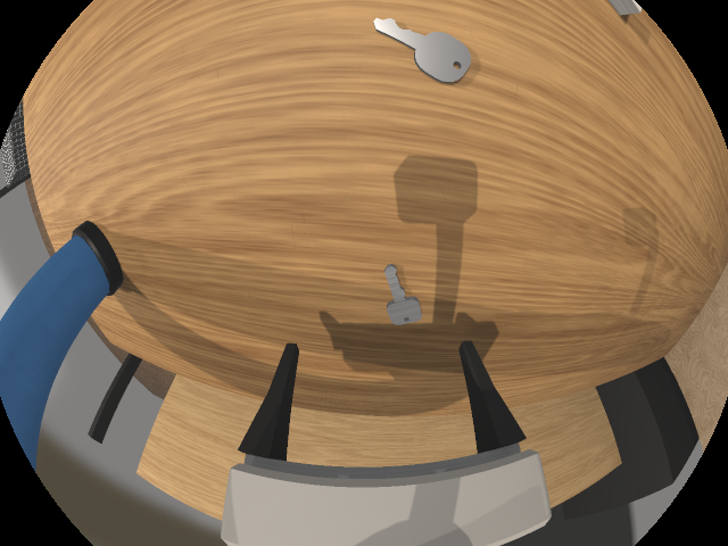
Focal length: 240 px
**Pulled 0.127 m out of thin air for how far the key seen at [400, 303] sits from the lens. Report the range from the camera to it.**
0.157 m

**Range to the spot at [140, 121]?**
0.083 m

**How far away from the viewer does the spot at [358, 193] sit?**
0.118 m

